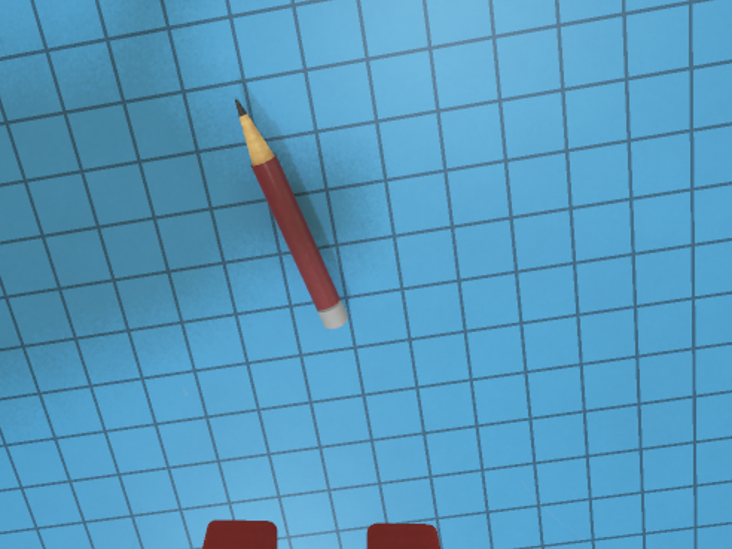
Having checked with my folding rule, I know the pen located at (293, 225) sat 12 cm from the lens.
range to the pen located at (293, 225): 12 cm
